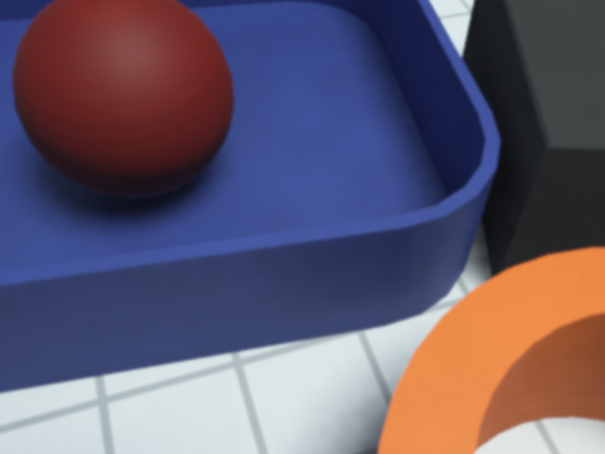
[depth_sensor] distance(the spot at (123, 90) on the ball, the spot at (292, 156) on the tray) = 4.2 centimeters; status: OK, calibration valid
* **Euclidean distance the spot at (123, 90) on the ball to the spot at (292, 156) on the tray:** 4.2 centimeters.
